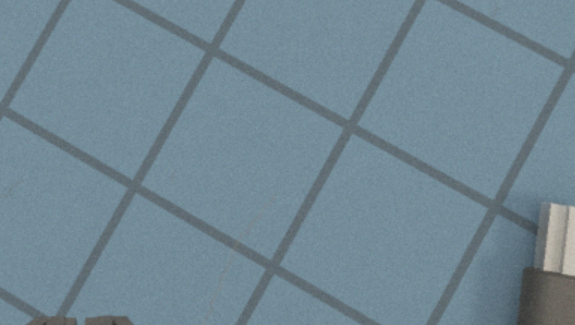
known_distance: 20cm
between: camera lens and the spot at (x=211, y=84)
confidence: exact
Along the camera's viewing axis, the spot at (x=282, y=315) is 20cm out.
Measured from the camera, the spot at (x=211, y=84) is 20cm away.
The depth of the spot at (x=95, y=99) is 19.9cm.
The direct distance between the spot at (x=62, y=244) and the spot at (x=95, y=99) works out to 3.6cm.
